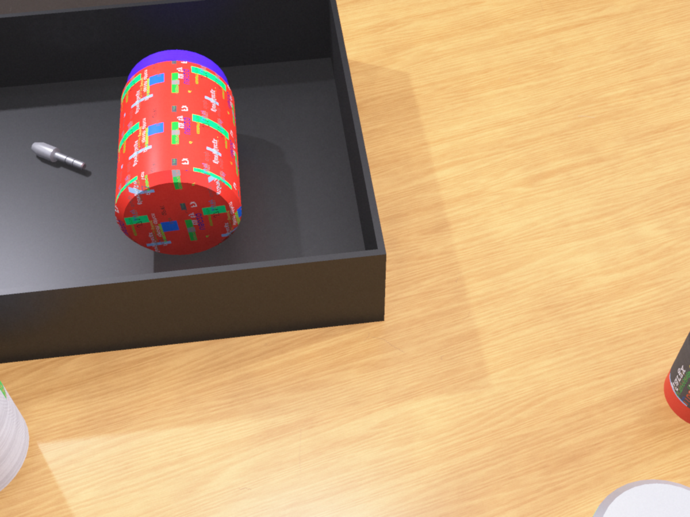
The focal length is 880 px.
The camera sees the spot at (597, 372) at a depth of 592 mm.
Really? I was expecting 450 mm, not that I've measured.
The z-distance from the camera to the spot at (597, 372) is 592 mm.
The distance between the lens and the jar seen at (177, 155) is 600 mm.
